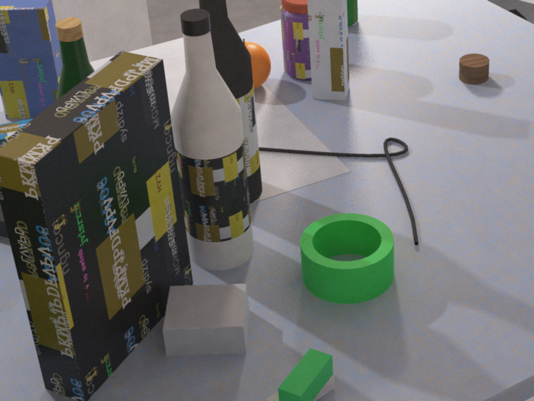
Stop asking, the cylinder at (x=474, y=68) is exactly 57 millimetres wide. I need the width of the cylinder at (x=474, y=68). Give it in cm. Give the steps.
Real size: about 5.7 cm (given)
So the width is 5.7 cm.
